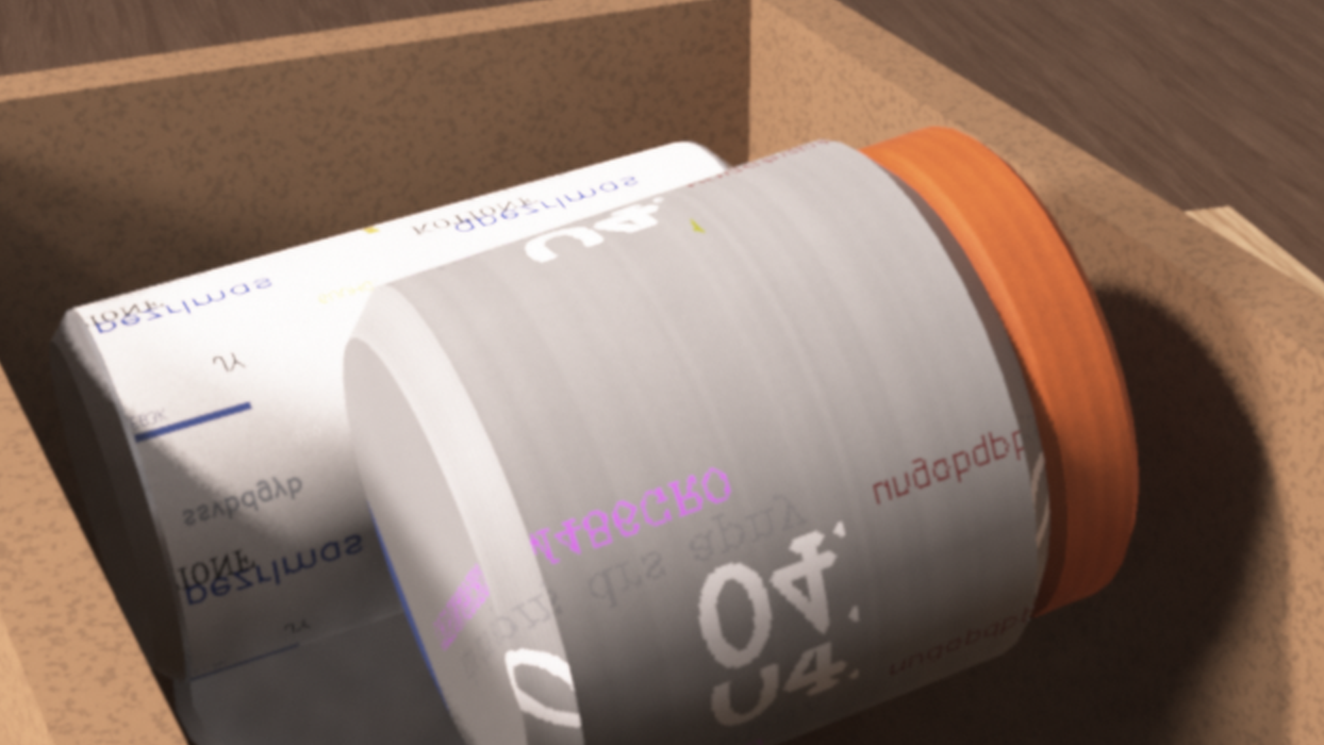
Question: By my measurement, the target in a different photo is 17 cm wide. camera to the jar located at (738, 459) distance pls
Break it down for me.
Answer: Actual size ~ 7.9 cm
Edges: (663, 192), (838, 718)
Size in the image = sqrt((838 - 663)**2 + (718 - 192)**2) = 554 px
Focal length ~ 2520 px
Distance = focal length * actual size / size in the image = 2520 * 7.9 / 554 = 35.9 cm
